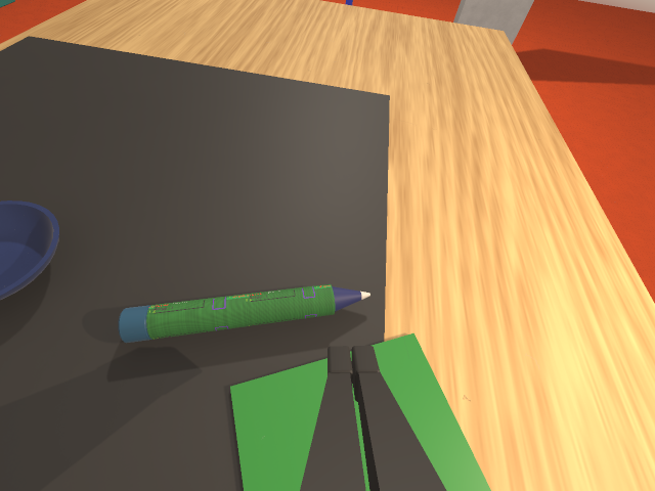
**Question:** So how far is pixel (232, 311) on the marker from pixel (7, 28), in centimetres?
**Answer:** 268.6 cm

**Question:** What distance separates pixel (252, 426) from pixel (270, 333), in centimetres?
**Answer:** 4.8 cm

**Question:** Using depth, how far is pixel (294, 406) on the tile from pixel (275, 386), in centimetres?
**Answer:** 1.4 cm

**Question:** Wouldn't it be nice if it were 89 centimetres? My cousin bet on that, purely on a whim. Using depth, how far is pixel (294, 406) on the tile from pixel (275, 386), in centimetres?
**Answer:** 1.4 cm

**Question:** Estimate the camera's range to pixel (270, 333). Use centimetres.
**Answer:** 18.8 cm

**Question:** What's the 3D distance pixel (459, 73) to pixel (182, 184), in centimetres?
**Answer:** 39.7 cm

